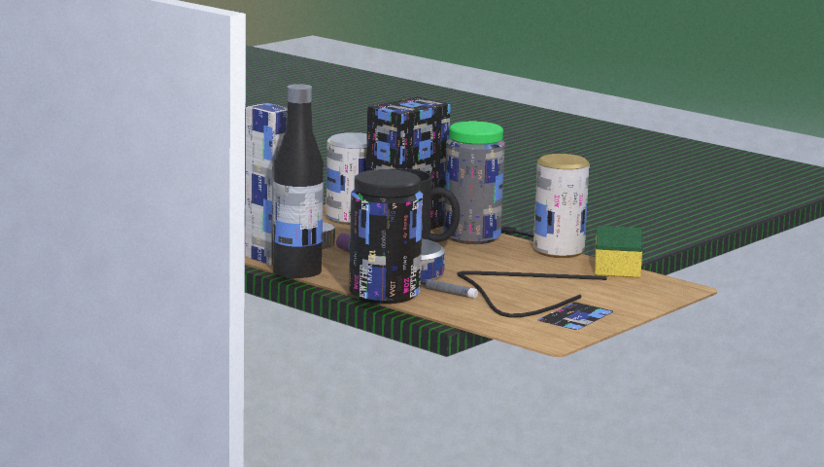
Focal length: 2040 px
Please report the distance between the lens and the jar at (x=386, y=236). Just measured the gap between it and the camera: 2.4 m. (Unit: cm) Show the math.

Distance from the camera: about 240.0 cm (given)
No estimate is needed, so the answer is 240.0 cm.
